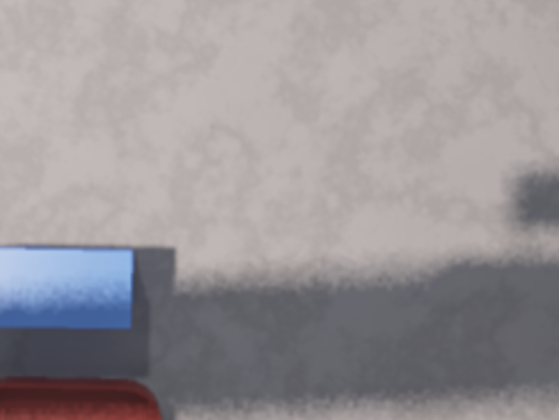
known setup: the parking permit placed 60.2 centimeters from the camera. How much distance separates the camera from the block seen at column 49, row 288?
34.3 centimeters

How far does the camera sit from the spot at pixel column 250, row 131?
42.2 centimeters

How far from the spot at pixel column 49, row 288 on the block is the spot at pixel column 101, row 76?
13.7 centimeters

